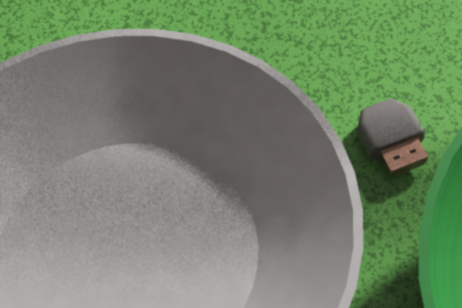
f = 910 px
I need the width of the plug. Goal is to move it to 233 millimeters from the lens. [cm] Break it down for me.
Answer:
Distance from the camera ≈ 31.3 cm
Endpoints: (365, 150), (419, 123)
Size in the image = √((419 - 365)² + (150 - 123)²) = 60 px
True size = distance from the camera × size in the image / focal length = 31.3 × 60 / 910 = 2.1 cm
